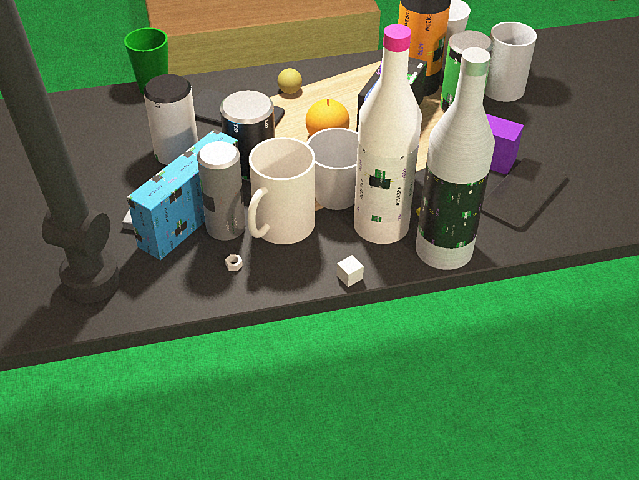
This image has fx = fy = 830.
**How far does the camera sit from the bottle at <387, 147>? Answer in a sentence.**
It's 99 cm away.

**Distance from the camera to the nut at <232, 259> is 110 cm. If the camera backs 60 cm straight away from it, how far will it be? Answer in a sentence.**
Going by the figure you gave, it's 170 cm.

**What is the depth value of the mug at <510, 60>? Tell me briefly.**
130 cm from the camera.

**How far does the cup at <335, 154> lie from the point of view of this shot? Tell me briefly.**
119 cm from the camera.

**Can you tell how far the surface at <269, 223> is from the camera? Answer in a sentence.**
The camera is 110 cm from the surface at <269, 223>.

